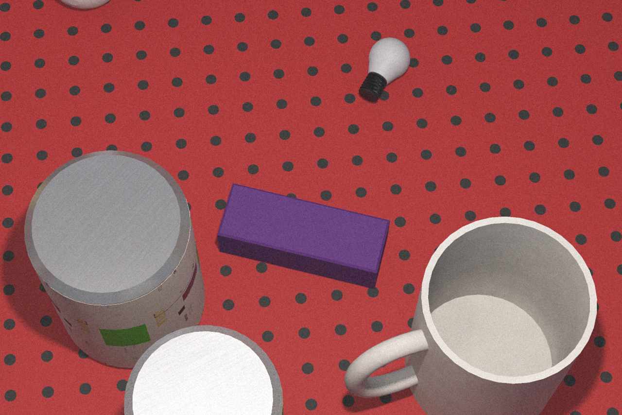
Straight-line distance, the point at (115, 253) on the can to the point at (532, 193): 10 inches.
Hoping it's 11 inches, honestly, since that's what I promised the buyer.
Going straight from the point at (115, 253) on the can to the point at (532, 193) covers 10 inches.
